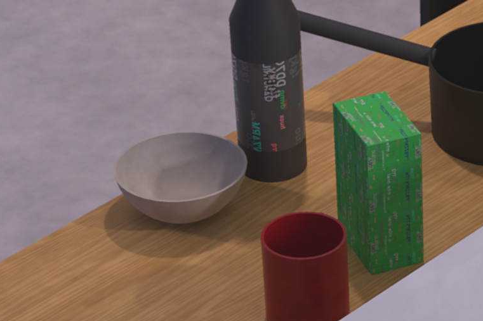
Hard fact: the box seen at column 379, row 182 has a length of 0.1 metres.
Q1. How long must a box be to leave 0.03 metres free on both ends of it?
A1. 0.16 metres.

